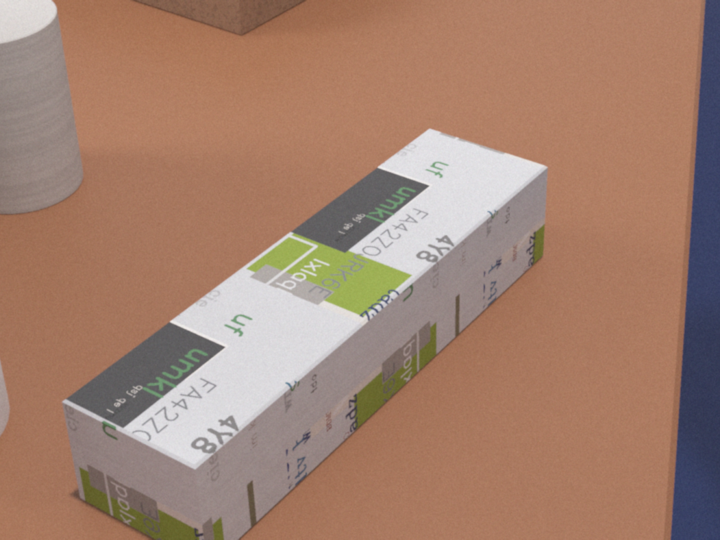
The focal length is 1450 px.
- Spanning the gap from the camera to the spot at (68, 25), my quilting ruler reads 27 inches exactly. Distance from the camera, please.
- 27 inches
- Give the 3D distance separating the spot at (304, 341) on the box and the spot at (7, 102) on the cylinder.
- Approximately 6.8 inches
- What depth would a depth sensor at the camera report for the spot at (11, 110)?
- Approximately 20.7 inches
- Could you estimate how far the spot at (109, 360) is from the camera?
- Approximately 18.7 inches
